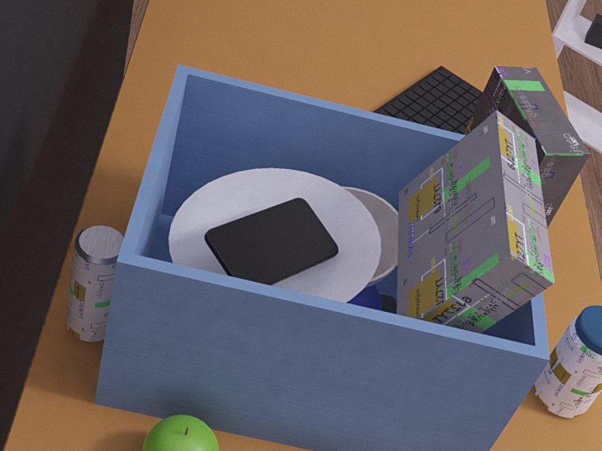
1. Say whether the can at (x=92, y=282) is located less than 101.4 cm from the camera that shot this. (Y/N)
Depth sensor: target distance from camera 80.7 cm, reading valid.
Y.
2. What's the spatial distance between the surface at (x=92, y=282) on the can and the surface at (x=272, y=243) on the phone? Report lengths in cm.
14.8 cm.
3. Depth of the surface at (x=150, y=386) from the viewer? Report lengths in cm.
80 cm.
